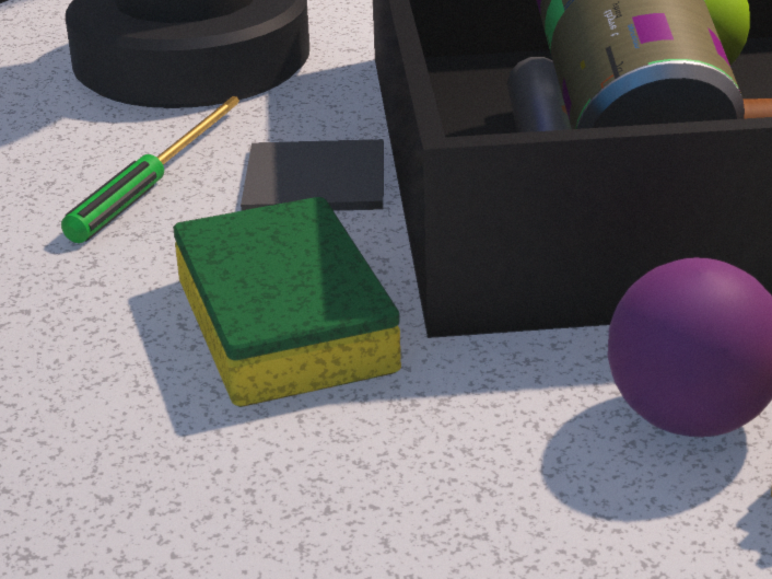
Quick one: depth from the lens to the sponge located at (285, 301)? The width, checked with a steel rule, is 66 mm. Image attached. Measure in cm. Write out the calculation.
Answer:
Real span = 6.6 cm (from the question)
Opposite edges: (196, 317), (377, 278)
Apparent span = sqrt((377 - 196)**2 + (317 - 278)**2) = 185 px
Focal length ~ 1510 px
Distance = focal length * real span / apparent span = 1510 * 6.6 / 185 = 53.9 cm
